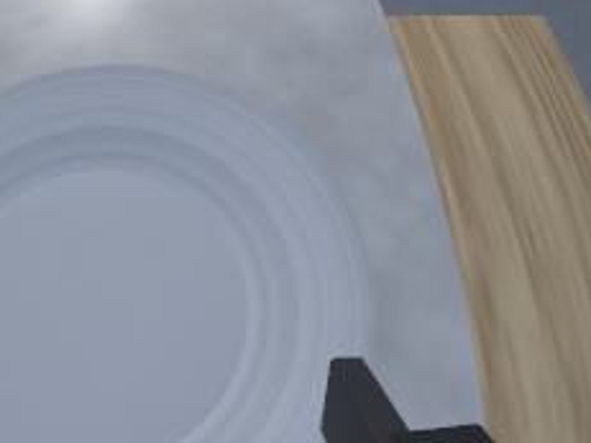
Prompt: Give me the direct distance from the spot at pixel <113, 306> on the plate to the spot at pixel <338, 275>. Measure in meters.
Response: 0.099 m

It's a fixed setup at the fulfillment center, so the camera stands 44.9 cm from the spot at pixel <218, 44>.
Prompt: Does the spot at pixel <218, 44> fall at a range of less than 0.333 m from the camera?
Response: Nope

